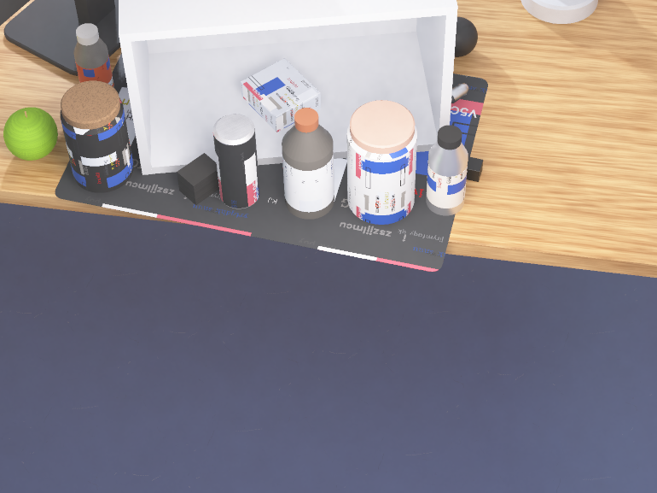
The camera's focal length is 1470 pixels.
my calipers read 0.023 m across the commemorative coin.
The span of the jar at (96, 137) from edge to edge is 0.08 m.
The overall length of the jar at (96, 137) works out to 0.15 m.
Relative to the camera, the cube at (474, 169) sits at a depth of 1.92 m.
